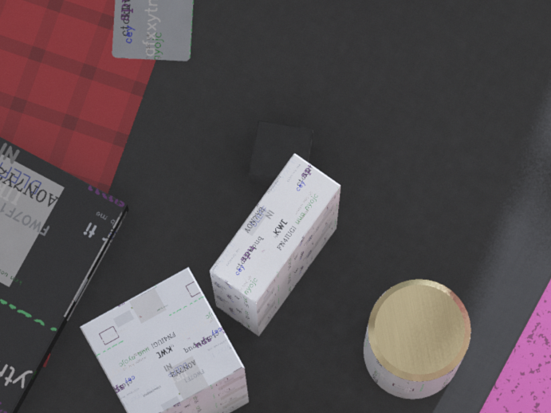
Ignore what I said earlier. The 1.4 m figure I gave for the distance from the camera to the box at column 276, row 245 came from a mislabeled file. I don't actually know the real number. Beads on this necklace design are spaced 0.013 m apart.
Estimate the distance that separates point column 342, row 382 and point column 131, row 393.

0.26 m.

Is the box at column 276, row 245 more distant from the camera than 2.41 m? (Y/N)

N.

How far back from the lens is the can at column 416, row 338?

1.92 m.

